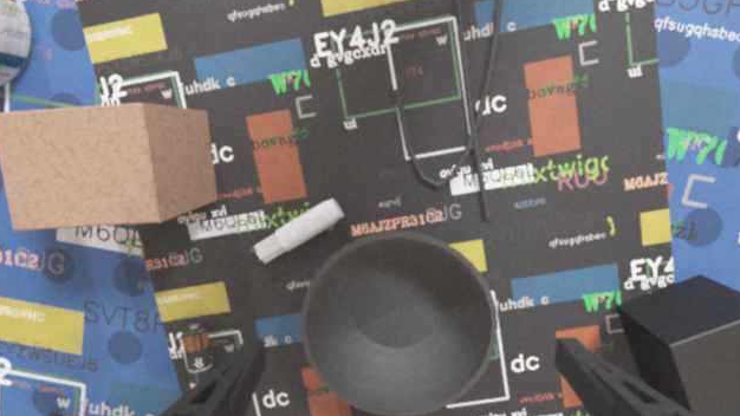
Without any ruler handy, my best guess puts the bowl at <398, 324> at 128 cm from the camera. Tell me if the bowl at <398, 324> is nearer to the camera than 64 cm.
yep
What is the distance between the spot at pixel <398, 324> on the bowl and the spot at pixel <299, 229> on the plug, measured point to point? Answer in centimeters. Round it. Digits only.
8
